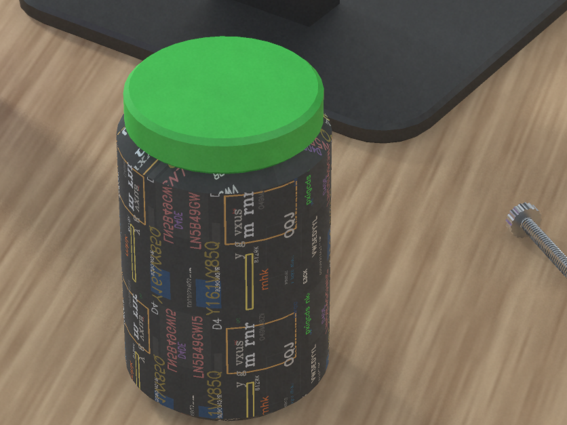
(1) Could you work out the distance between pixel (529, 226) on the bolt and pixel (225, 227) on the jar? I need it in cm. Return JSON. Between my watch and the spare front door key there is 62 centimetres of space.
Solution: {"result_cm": 18.9}
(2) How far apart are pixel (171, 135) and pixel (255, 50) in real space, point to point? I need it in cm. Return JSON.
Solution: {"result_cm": 6.2}
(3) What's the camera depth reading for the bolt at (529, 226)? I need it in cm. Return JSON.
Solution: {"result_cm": 113.4}
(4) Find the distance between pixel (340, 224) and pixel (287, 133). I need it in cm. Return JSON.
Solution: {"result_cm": 17.6}
